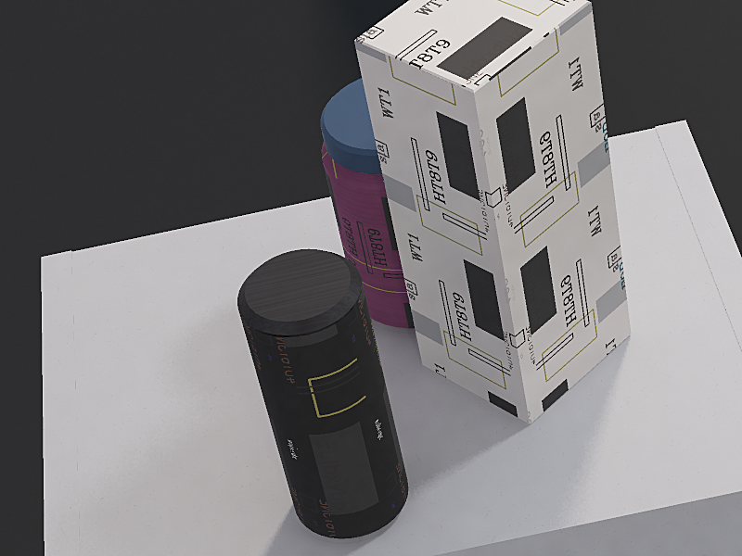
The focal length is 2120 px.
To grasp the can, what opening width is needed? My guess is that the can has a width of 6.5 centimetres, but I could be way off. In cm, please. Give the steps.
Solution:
Depth: about 91.2 cm
Endpoints: (267, 408), (384, 379)
Apparent span = sqrt((384 - 267)^2 + (408 - 379)^2) = 121 px
Real span = depth * apparent span / focal length = 91.2 * 121 / 2120 = 5.2 cm
